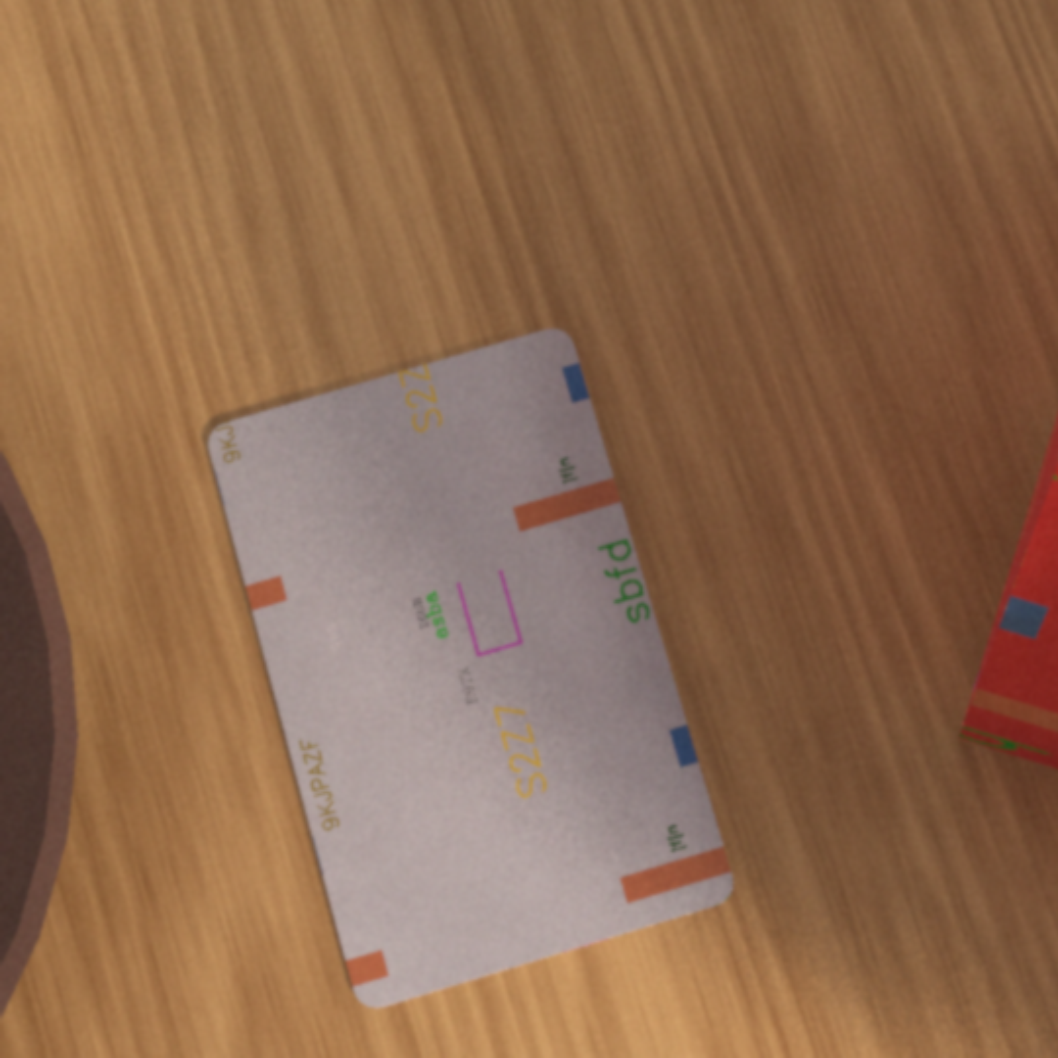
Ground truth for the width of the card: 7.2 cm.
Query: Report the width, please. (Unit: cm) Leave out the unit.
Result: 7.2
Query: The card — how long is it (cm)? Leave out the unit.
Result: 11.4
